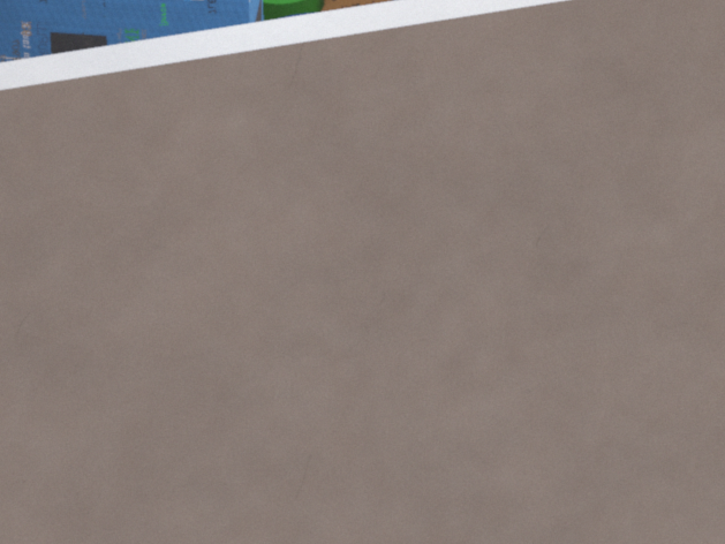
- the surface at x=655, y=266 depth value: 221 centimetres
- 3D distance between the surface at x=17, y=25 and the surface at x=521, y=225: 49 centimetres
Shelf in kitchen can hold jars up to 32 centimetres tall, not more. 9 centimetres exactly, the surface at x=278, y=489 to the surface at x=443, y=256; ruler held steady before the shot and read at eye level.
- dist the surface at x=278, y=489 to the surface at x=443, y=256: 9 centimetres
